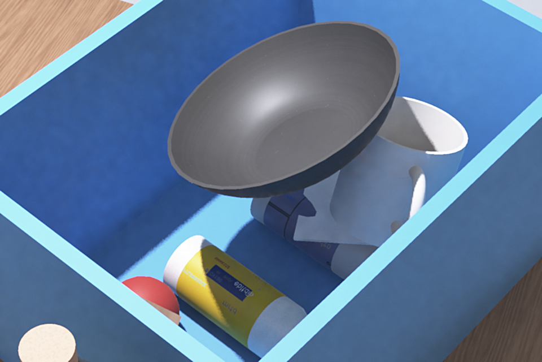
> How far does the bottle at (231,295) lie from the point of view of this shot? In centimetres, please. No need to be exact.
106 cm
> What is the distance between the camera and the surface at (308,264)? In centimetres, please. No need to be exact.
114 cm
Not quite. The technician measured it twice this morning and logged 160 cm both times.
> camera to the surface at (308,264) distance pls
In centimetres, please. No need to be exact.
160 cm
